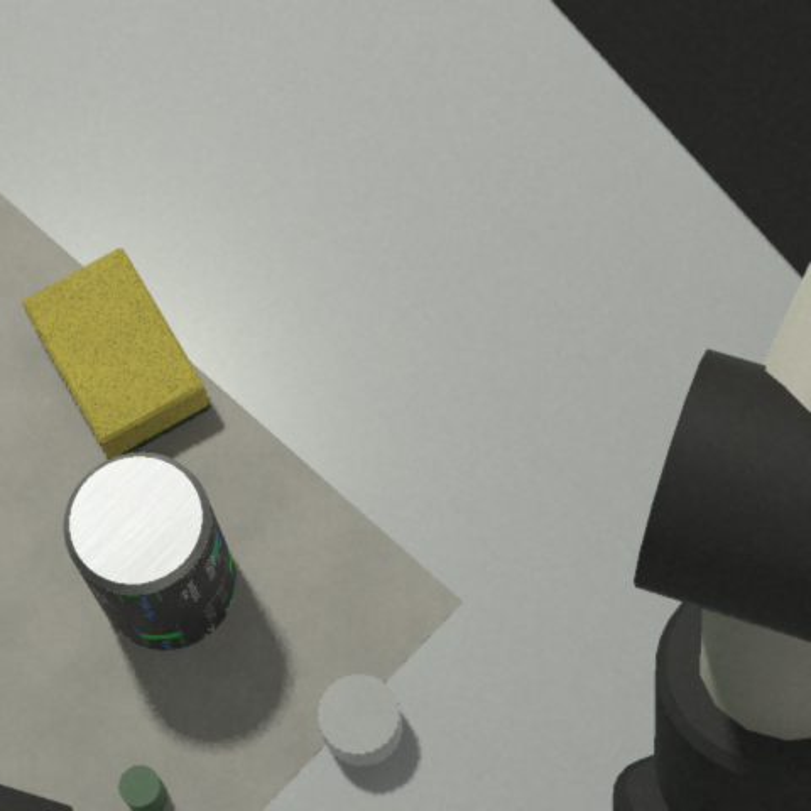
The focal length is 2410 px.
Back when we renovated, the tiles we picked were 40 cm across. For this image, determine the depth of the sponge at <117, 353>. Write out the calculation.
Real size ~ 10.2 cm
Edge pixels: (72, 274), (163, 434)
Size in pixels = sqrt((163 - 72)**2 + (434 - 274)**2) = 184 px
Depth = focal length * real size / size in pixels = 2410 * 10.2 / 184 = 133.6 cm
